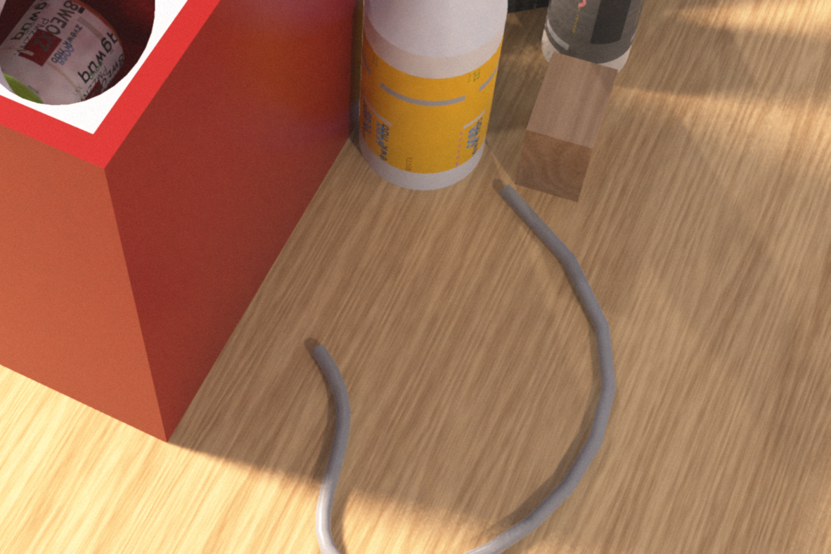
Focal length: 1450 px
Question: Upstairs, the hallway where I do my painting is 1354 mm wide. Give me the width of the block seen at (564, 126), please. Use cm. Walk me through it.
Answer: Distance from the camera ~ 68.5 cm
Opposite edges: (531, 116), (598, 136)
Apparent size = sqrt((598 - 531)**2 + (136 - 116)**2) = 70 px
True size = distance from the camera * apparent size / focal length = 68.5 * 70 / 1450 = 3.3 cm
